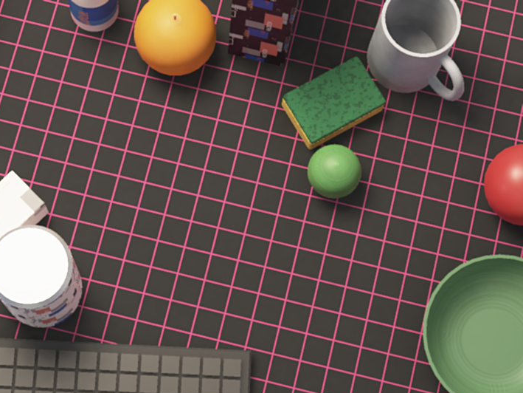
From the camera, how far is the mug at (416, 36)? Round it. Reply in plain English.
The camera sees the mug at (416, 36) at a depth of 1.26 m.
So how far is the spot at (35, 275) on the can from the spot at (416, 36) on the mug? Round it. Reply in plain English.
The direct distance between the spot at (35, 275) on the can and the spot at (416, 36) on the mug works out to 0.46 m.
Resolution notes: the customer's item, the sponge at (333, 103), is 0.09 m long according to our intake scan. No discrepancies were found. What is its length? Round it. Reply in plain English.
Along its longest axis, the sponge at (333, 103) measures 0.09 m.
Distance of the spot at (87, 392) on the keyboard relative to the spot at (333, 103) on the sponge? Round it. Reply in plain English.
The distance from the spot at (333, 103) on the sponge to the spot at (87, 392) on the keyboard is 0.37 m.
